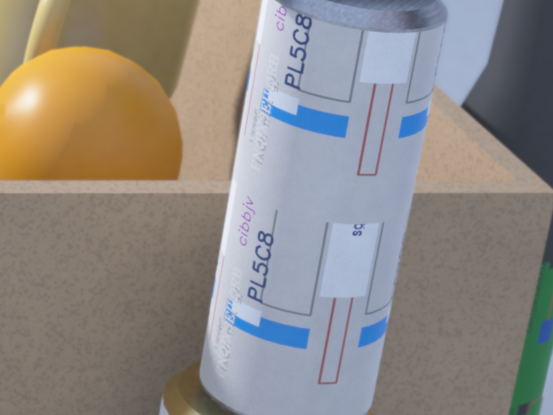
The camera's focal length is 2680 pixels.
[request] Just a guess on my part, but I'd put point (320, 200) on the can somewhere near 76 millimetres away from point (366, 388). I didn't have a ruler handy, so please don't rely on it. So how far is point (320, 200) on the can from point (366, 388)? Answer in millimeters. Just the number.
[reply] 68
